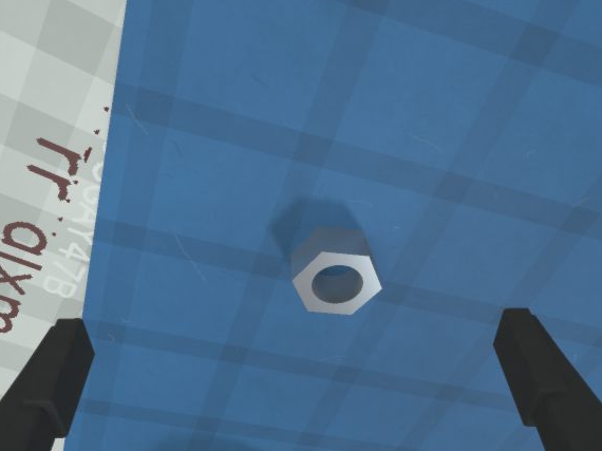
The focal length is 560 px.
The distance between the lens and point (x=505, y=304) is 0.208 meters.
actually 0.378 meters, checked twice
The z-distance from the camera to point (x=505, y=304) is 0.378 meters.
